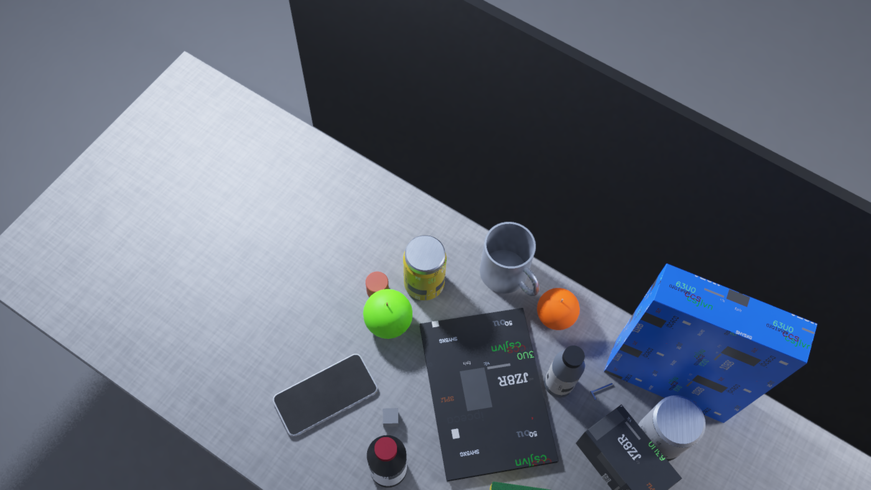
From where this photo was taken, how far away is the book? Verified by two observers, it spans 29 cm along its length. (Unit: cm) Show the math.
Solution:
Actual size: about 29.0 cm (as stated)
Opposite edges: (475, 315), (502, 471)
Apparent size = sqrt((502 - 475)^2 + (471 - 315)^2) = 158 px
Focal length: about 840 px
Distance from the camera = focal length * actual size / apparent size = 840 * 29.0 / 158 = 154.2 cm
